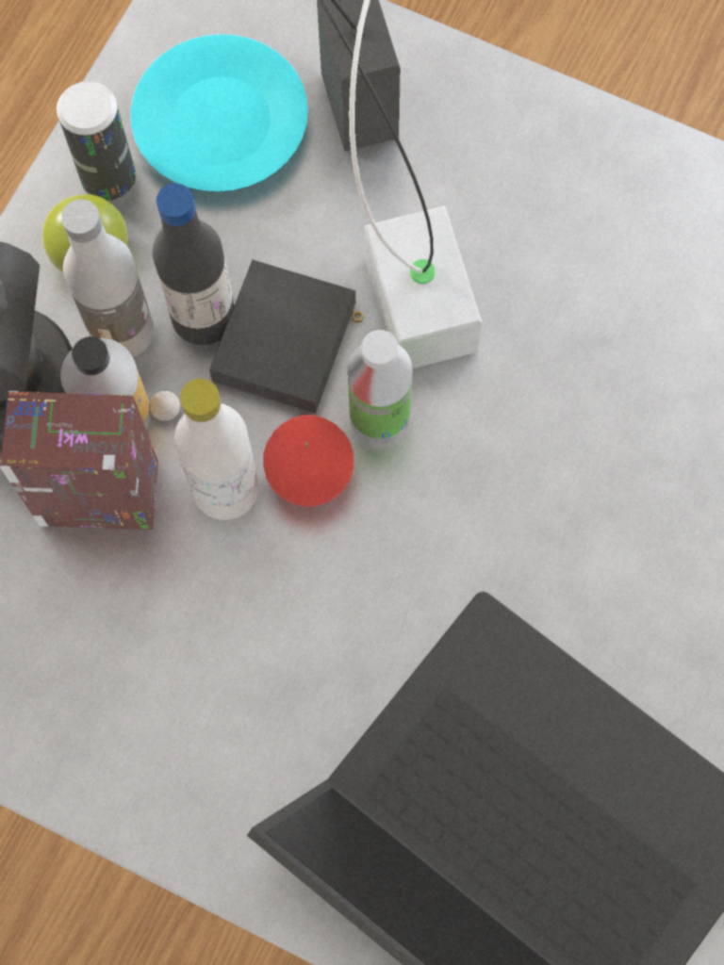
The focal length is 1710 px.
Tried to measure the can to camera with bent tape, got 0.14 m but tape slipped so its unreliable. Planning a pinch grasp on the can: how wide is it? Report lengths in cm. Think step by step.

Depth ≈ 153.7 cm
Edges: (70, 150), (124, 131)
Size in pixels = √((124 - 70)² + (150 - 131)²) = 57 px
Real size = depth × size in pixels / focal length = 153.7 × 57 / 1710 = 5.1 cm
